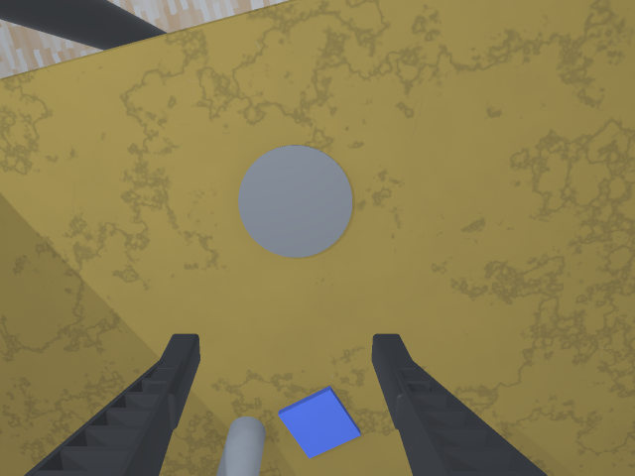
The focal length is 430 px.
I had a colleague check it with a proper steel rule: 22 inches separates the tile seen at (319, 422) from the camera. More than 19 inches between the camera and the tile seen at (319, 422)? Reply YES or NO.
YES.
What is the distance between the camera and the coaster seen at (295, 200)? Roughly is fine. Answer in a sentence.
The depth of the coaster seen at (295, 200) is 19 inches.
